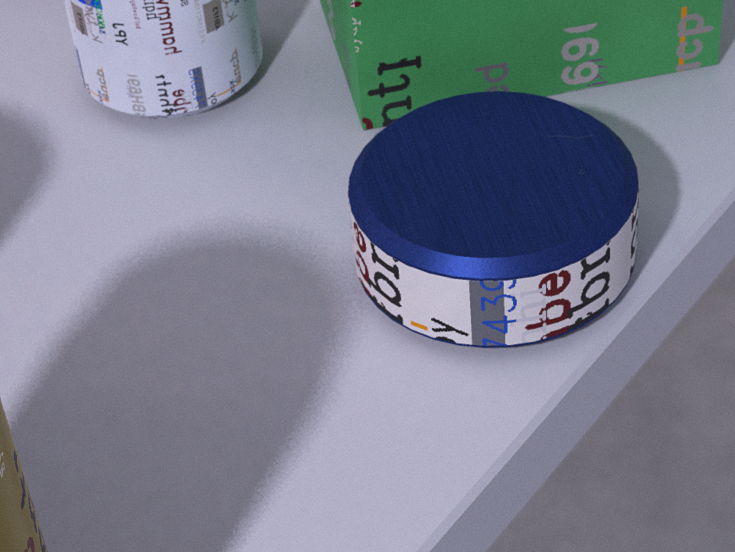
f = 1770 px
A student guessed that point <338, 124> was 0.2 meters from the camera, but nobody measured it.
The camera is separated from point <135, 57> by 0.58 meters.
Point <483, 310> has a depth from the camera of 0.5 meters.
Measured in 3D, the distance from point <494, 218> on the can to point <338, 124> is 0.11 meters.
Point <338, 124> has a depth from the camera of 0.6 meters.
